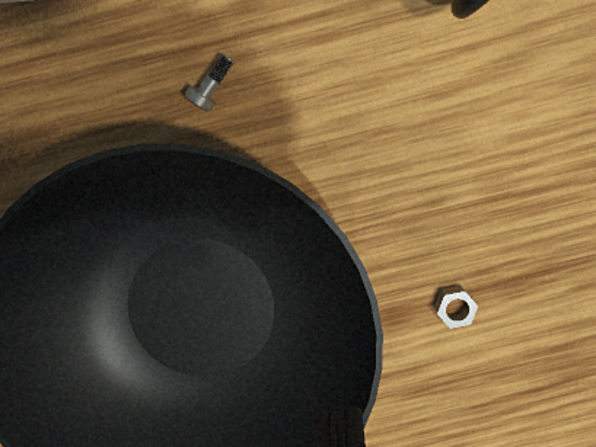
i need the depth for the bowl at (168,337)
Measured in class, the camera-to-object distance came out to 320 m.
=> 320 m can't be right. It looks like about 320 millimetres.
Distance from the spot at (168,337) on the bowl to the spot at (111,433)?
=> 55 millimetres
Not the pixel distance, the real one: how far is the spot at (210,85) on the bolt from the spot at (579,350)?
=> 248 millimetres
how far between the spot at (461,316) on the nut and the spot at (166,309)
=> 160 millimetres
